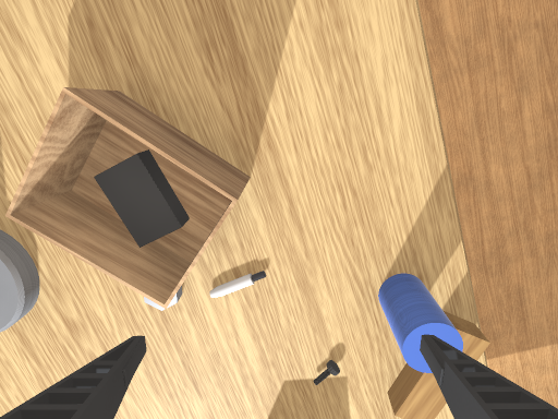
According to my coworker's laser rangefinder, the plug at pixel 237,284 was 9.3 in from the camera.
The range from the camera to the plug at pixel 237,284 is 9.3 in.
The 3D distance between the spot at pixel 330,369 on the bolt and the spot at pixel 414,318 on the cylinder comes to 3.5 in.
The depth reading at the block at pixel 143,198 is 8.2 in.
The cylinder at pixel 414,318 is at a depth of 7.6 in.
